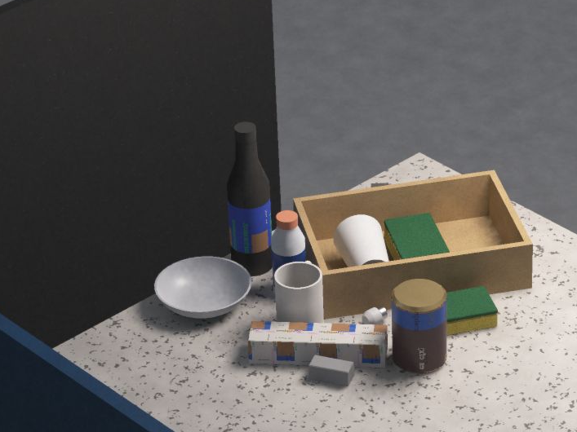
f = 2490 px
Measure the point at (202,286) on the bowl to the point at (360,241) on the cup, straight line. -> Around 0.23 m.
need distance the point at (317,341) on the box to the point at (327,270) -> Around 0.12 m.
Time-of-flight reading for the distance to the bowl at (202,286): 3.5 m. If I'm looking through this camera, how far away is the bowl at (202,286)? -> 3.5 m.
